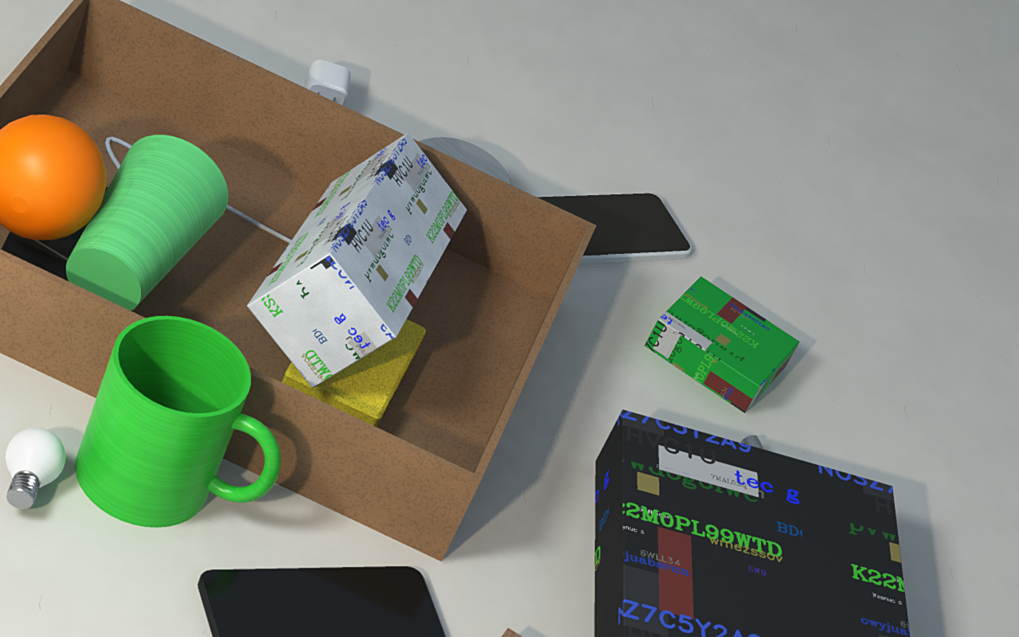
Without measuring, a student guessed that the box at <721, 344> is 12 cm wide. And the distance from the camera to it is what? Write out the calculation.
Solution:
Real size ~ 9.1 cm
Edge pixels: (669, 308), (774, 379)
Size in the image = sqrt((774 - 669)**2 + (379 - 308)**2) = 127 px
Focal length ~ 2620 px
Depth = focal length * real size / size in the image = 2620 * 9.1 / 127 = 187.7 cm
